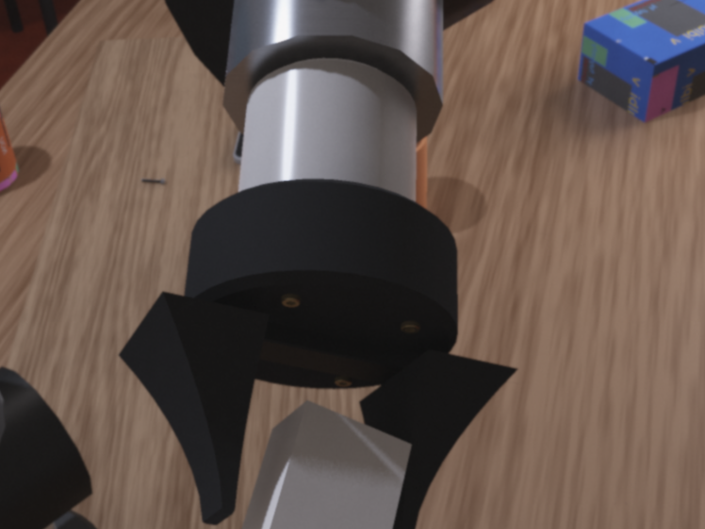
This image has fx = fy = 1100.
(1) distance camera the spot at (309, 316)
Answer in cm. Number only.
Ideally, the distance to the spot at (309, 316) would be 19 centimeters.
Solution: 29
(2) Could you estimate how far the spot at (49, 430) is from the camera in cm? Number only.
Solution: 57.9
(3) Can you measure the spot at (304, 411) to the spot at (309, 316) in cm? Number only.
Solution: 2.6
